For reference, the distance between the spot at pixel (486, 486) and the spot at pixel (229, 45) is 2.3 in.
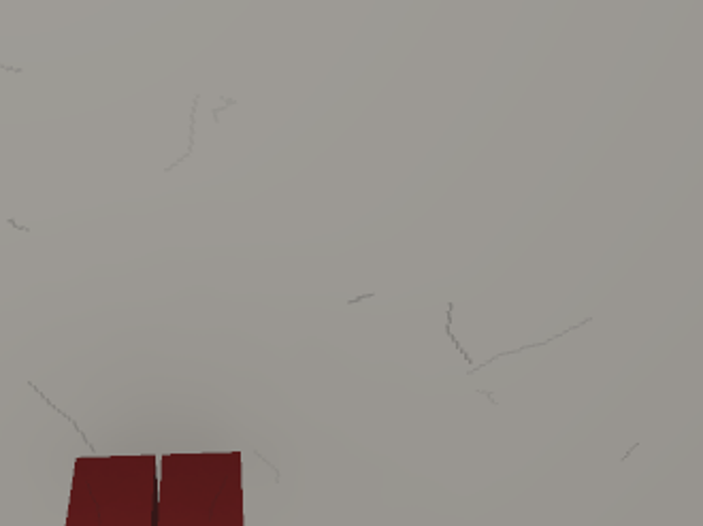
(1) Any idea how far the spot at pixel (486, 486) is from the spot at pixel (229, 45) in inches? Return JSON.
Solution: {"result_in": 2.3}
